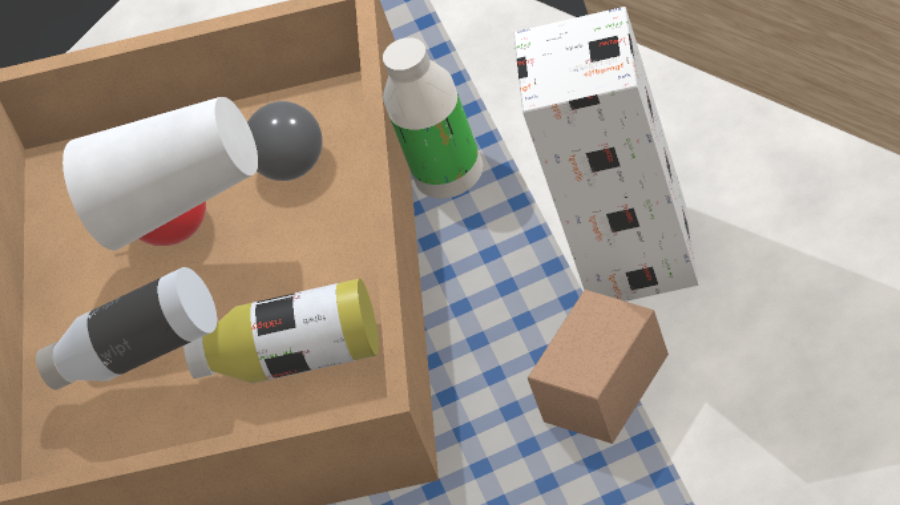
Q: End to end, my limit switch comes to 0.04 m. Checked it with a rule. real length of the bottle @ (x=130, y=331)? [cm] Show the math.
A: Depth ≈ 233.2 cm
Opposite edges: (40, 373), (209, 294)
Size in pixels = √((209 - 40)² + (373 - 294)²) = 187 px
Focal length ≈ 3460 px
Actual size = depth · size in pixels / focal length = 233.2 · 187 / 3460 = 12.6 cm
